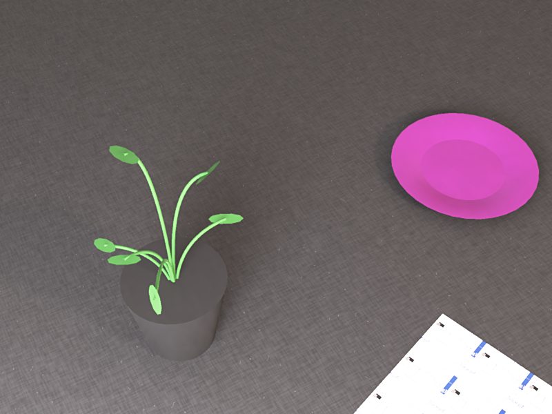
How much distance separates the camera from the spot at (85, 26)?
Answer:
~169.8cm
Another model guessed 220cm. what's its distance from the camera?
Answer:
~169.8cm
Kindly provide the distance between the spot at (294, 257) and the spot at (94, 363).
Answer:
~34.9cm
